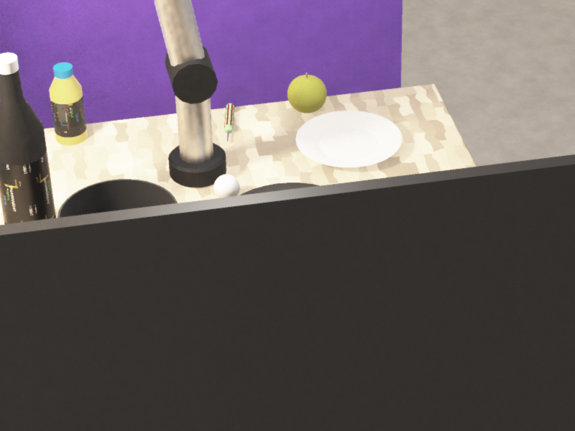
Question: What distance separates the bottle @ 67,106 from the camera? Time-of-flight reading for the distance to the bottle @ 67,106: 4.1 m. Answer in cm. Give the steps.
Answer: Distance from the camera = 410.0 cm (from the question)
No estimate is needed, so the answer is 410.0 cm.
